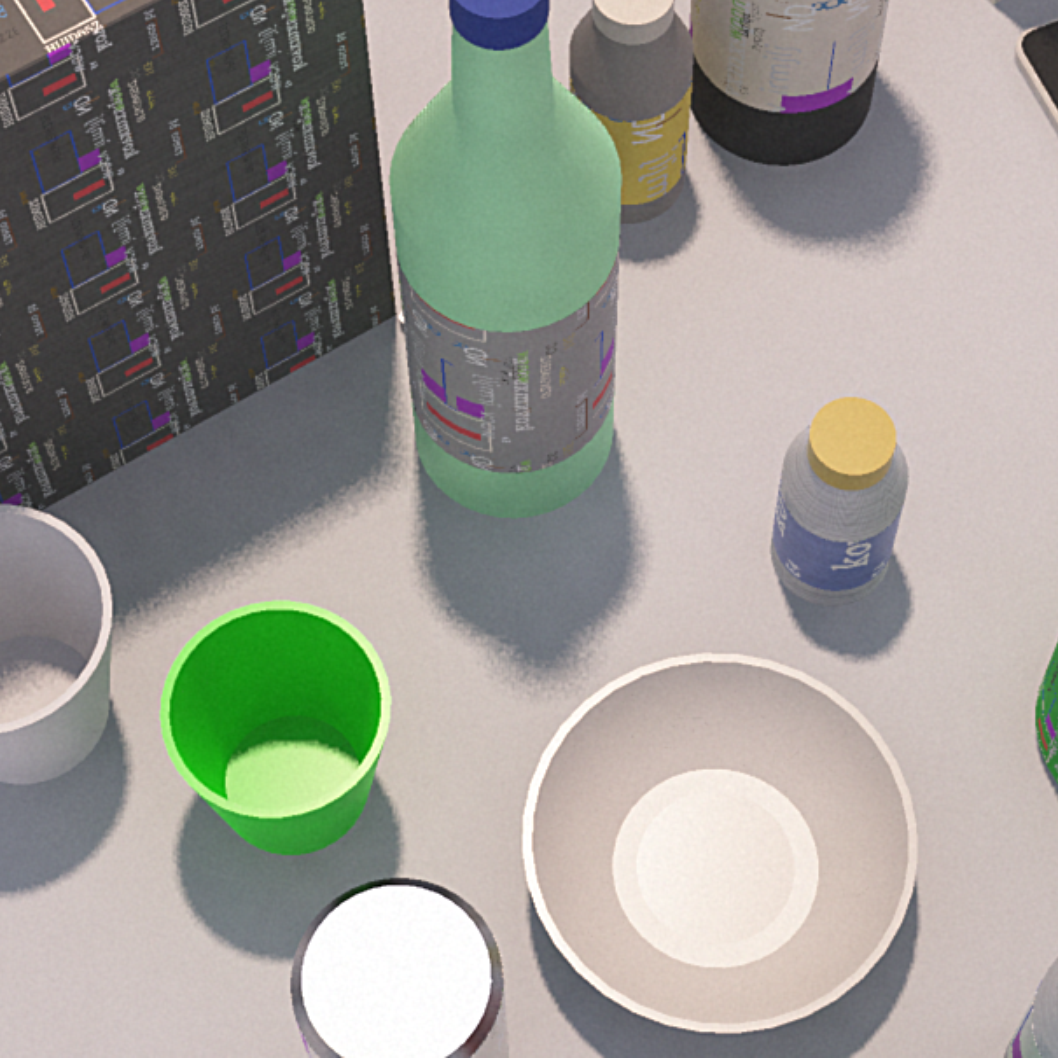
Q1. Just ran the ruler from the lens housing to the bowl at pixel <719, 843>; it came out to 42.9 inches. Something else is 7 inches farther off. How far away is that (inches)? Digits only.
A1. 49.9

